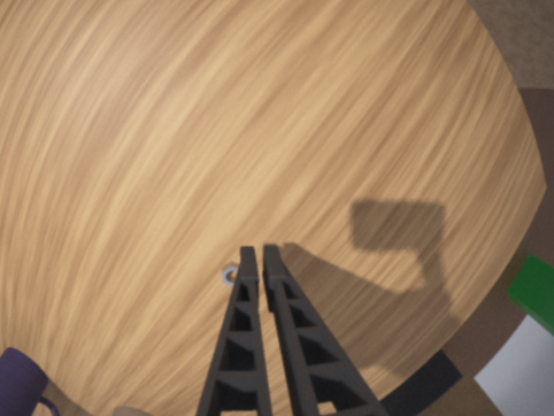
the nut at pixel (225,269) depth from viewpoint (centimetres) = 14.5
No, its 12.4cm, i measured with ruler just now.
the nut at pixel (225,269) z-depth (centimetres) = 12.4
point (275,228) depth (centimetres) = 12.8
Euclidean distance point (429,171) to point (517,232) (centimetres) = 16.7
